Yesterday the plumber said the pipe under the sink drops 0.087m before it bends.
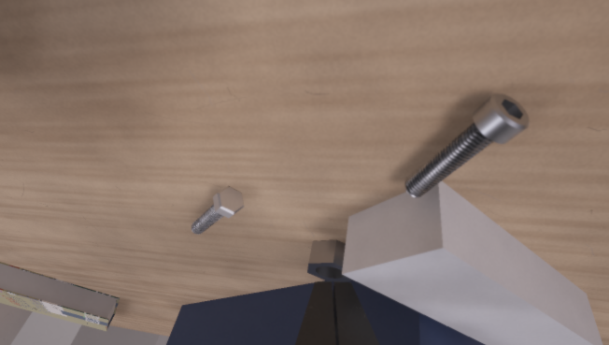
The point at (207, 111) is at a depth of 0.088m.
